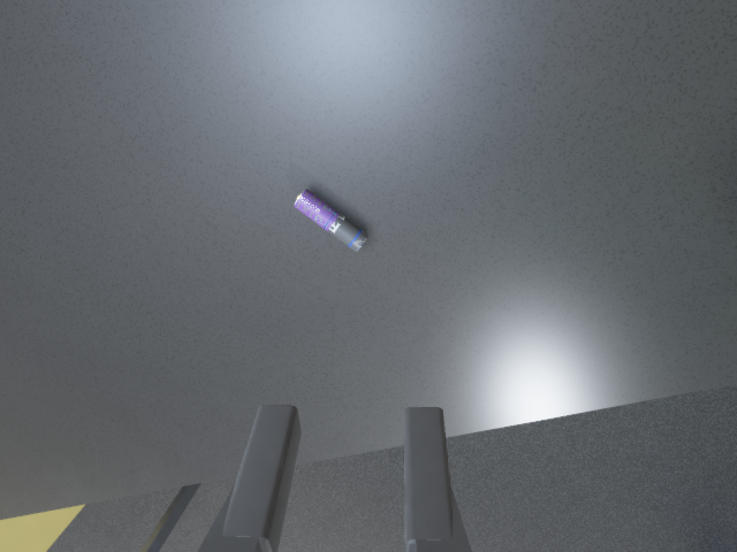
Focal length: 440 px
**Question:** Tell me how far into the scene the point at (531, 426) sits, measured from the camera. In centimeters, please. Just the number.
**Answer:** 142.9

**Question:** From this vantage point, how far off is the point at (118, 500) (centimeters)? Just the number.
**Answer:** 232.7

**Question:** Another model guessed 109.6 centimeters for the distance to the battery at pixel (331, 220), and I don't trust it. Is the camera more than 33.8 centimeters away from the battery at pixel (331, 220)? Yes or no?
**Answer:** no

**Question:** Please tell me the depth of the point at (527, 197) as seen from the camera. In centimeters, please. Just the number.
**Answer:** 25.8

